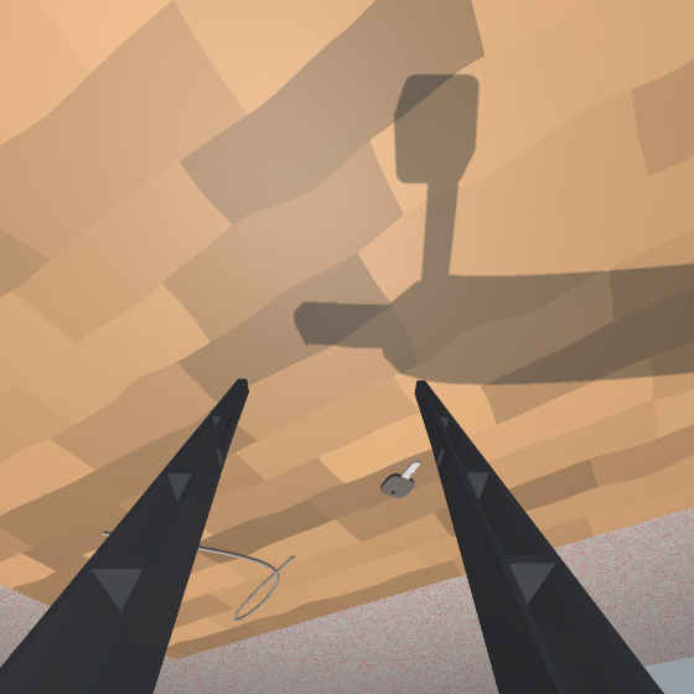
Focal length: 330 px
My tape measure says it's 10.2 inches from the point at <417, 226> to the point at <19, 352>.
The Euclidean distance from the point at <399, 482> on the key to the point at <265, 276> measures 7.9 inches.
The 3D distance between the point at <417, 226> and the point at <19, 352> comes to 10.2 inches.
